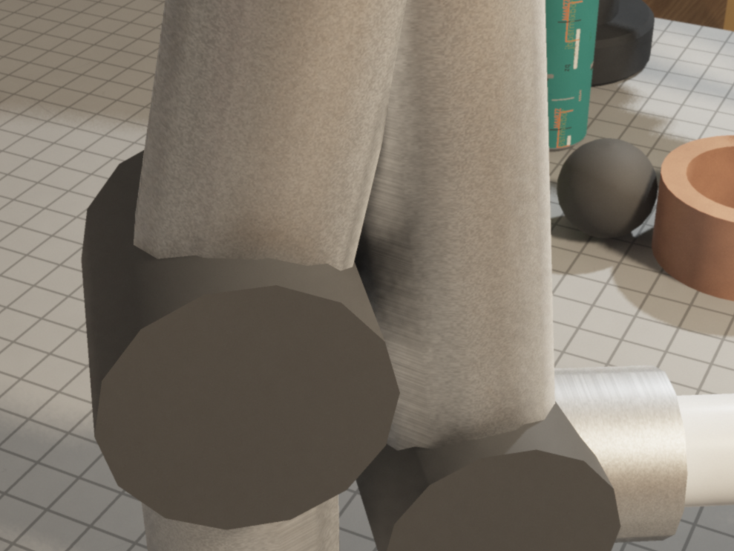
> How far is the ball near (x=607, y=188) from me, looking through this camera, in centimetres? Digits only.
75.4
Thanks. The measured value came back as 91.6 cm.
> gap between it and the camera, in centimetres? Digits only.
91.6
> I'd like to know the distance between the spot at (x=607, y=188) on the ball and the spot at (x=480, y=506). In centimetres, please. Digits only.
42.5
